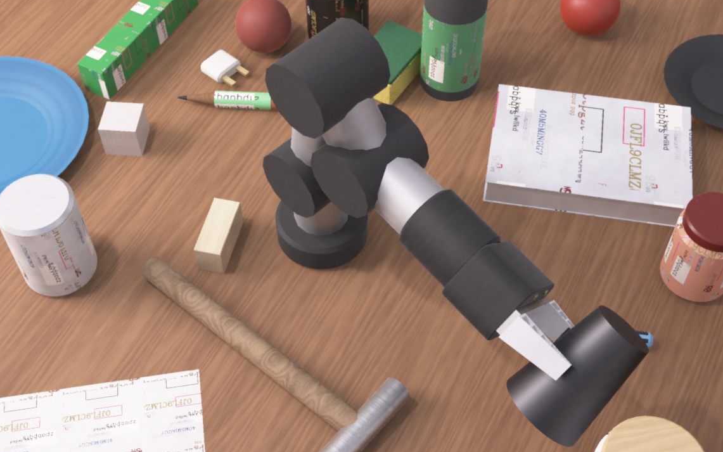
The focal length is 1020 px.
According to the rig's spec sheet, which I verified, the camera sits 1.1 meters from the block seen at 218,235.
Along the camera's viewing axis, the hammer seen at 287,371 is 1.012 meters out.
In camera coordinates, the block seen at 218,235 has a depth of 1.1 meters.
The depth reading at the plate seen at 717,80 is 1.279 meters.
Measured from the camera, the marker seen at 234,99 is 1.247 meters away.
